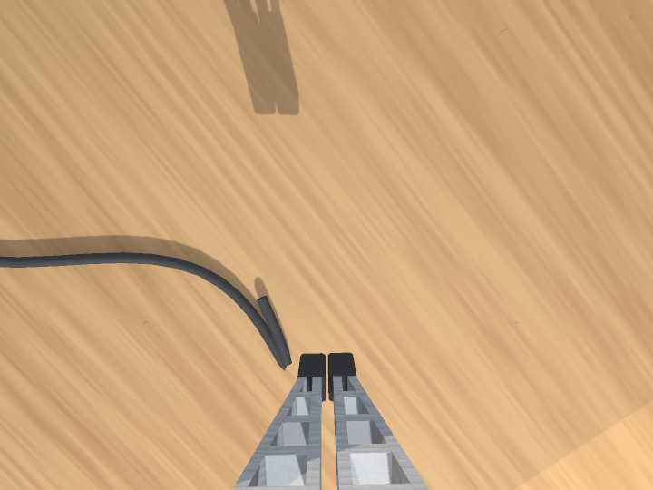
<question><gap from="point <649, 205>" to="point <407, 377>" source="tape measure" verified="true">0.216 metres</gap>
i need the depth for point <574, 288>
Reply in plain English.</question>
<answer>0.257 metres from the camera.</answer>
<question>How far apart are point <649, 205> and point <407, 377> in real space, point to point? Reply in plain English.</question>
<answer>0.216 metres</answer>
